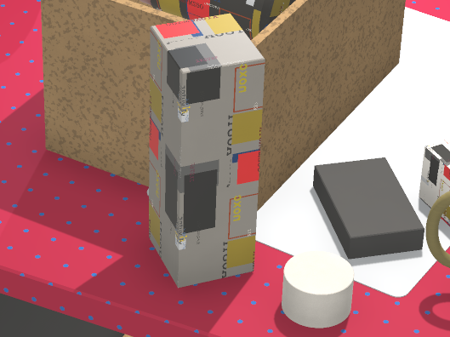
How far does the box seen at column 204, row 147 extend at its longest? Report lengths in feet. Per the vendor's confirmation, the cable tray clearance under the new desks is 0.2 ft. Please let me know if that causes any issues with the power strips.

about 0.7 ft

